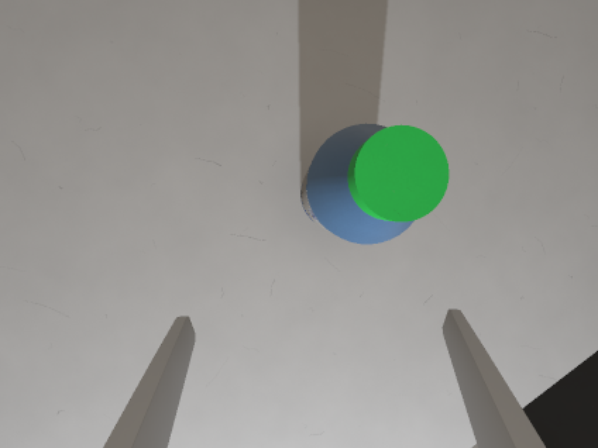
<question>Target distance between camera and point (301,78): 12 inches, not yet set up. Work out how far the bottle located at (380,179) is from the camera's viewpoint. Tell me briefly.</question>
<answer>About 4.1 inches from the camera.</answer>
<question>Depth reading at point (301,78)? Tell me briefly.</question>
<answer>Depth: 10 inches.</answer>
